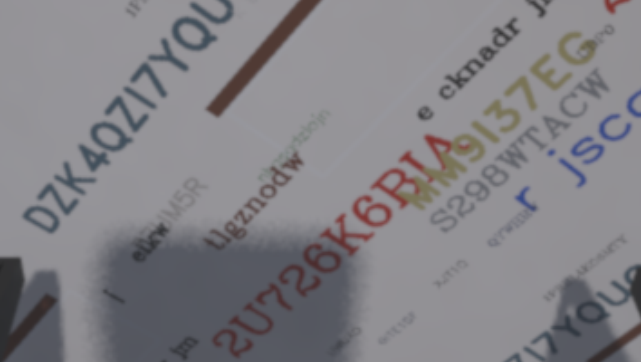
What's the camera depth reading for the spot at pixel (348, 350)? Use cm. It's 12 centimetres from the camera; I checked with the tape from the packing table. 12 centimetres
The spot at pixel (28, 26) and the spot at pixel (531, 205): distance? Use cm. 7 centimetres
